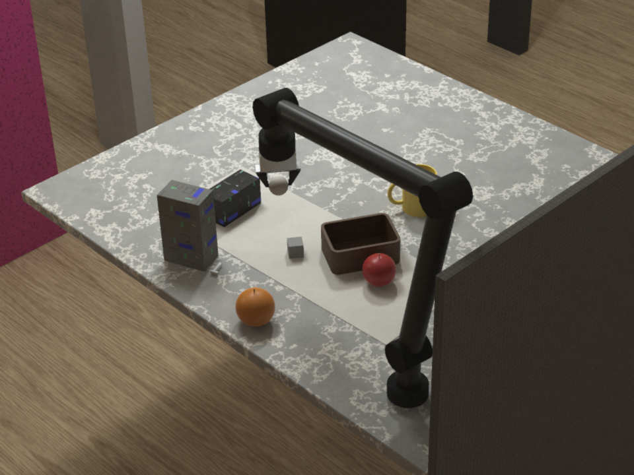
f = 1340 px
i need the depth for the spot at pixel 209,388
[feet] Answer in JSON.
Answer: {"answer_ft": 12.9}
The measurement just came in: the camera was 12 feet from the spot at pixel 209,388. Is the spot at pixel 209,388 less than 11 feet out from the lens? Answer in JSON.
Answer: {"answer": false}
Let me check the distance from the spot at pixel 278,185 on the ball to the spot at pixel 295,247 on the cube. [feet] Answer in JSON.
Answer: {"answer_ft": 0.8}
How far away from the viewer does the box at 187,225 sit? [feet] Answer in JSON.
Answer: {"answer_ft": 8.7}
